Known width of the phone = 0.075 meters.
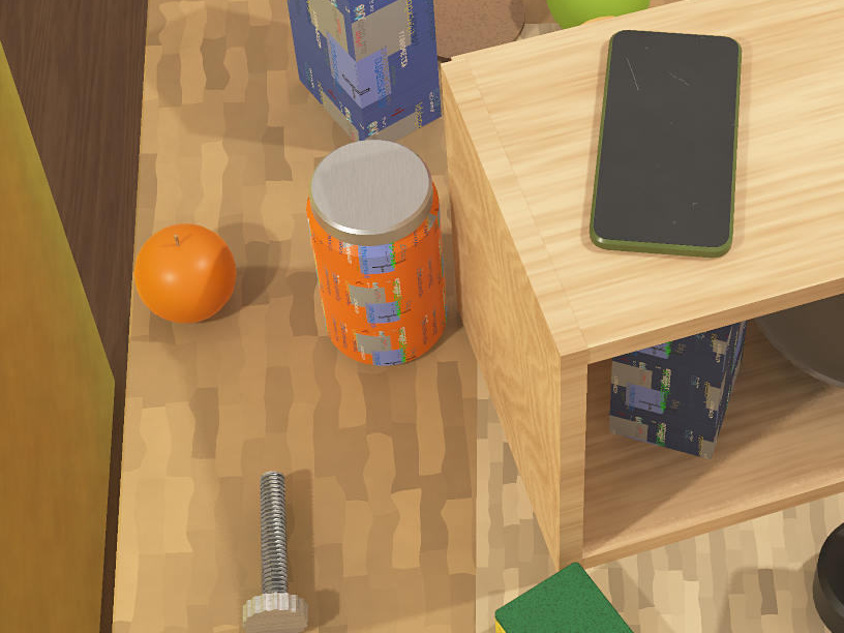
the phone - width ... 0.075 meters
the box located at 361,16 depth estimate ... 1.24 meters
